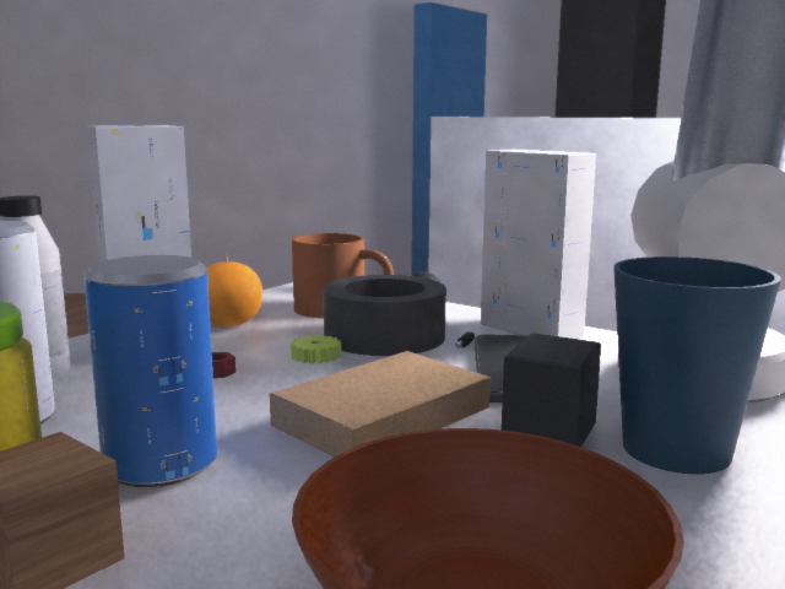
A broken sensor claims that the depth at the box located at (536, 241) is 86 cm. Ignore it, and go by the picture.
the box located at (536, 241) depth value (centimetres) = 68.4
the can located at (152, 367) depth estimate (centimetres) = 40.4
